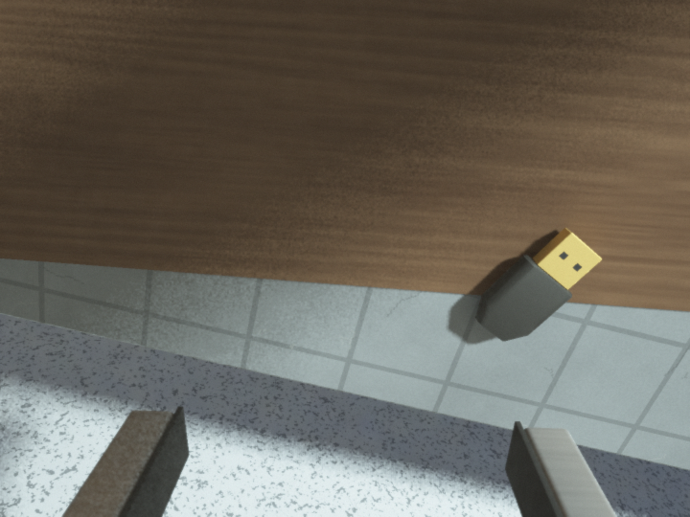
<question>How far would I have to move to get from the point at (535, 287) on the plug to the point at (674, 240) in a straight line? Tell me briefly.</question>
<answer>Around 0.04 m.</answer>
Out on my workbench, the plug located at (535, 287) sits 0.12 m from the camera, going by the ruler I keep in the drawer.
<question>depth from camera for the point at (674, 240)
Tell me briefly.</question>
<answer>The depth is 0.12 m.</answer>
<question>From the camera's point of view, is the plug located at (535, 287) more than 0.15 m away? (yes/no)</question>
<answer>no</answer>
